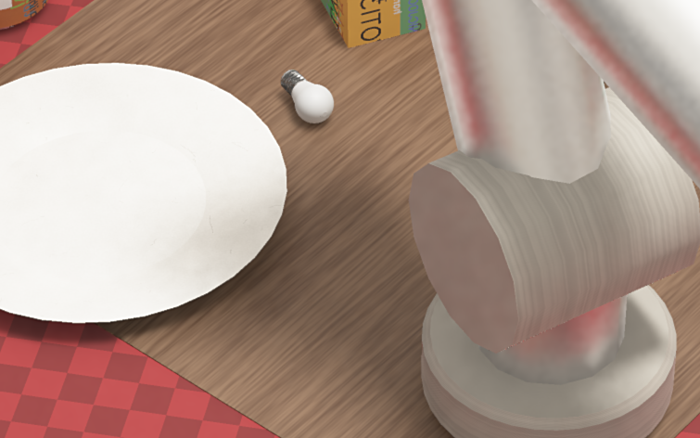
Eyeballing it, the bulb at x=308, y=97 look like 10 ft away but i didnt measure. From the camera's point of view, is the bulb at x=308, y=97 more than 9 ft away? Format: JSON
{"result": false}
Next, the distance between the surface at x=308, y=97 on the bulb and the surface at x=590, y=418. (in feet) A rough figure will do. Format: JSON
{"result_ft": 1}
